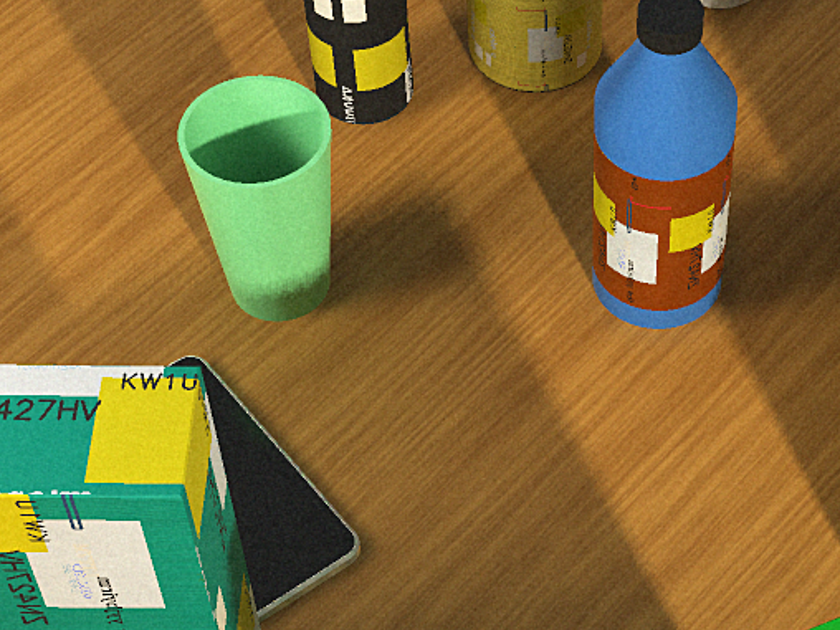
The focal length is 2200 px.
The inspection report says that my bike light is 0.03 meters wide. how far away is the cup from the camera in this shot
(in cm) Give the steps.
Actual size ≈ 6.2 cm
Edges: (197, 198), (329, 198)
Size in the image = 329 − 197 = 132 px
Depth = focal length × actual size / size in the image = 2200 × 6.2 / 132 = 103.3 cm
